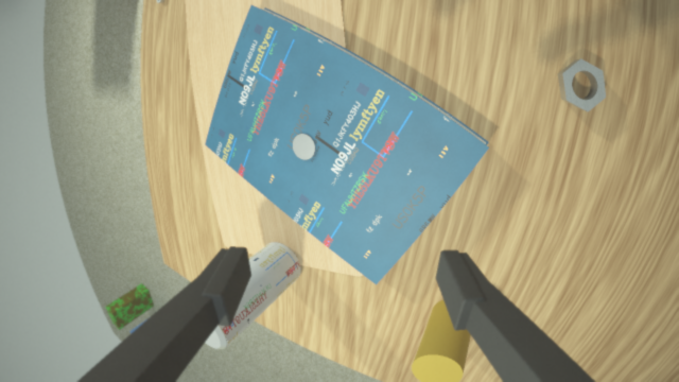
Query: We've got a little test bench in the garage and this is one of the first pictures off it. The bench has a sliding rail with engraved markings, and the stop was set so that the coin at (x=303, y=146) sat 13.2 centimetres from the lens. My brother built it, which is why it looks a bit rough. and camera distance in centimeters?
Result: 13.2 centimetres
